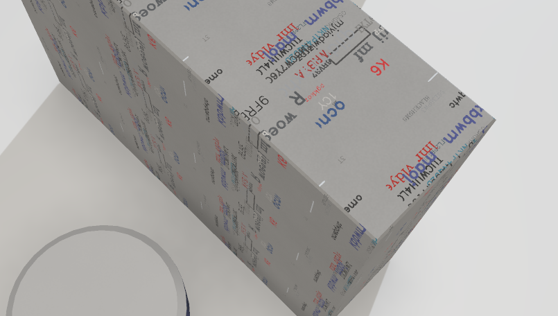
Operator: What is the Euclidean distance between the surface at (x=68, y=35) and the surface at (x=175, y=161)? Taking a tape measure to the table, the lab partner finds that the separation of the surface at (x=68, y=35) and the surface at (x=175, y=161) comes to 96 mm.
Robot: 96 mm
